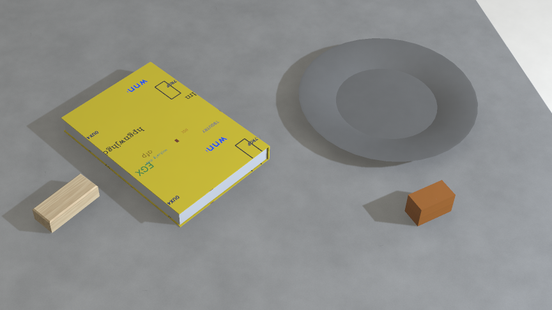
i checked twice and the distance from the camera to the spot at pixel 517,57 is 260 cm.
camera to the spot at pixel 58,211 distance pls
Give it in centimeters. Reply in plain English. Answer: That's 108 cm.
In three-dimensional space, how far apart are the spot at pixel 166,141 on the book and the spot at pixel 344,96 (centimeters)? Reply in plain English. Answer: 26.9 cm
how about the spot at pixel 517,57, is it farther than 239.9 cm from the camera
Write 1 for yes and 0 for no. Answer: 1
